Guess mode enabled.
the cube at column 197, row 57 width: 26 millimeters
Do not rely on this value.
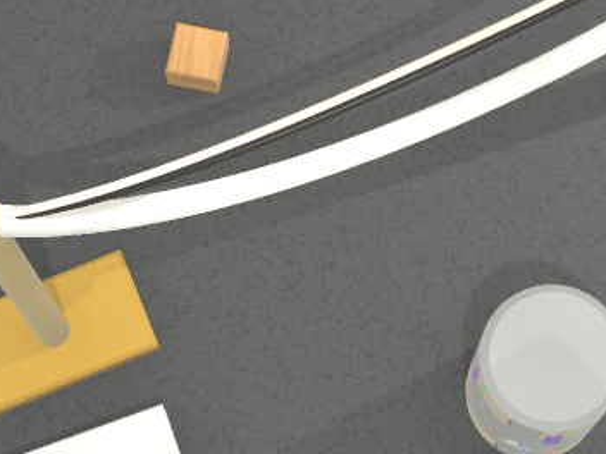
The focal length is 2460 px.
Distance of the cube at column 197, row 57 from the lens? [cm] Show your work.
Actual size: about 2.8 cm
Edges: (169, 52), (224, 63)
Size in the image = sqrt((224 - 169)^2 + (63 - 52)^2) = 56 px
Distance from the camera = focal length * actual size / size in the image = 2460 * 2.8 / 56 = 123.0 cm
